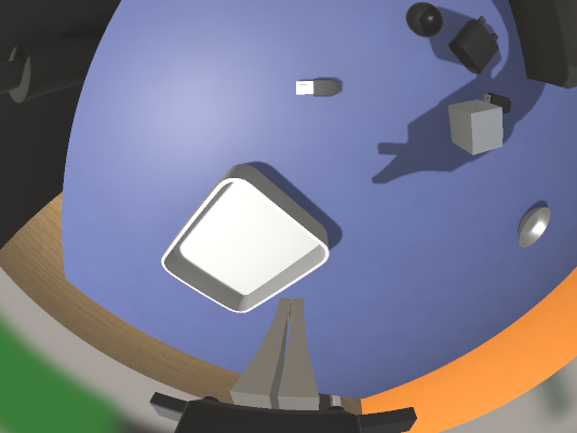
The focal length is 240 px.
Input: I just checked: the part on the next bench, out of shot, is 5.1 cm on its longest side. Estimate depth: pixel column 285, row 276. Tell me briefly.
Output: Maybe 30.2 cm.
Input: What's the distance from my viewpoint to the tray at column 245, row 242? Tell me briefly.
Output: Depth: 29.3 cm.
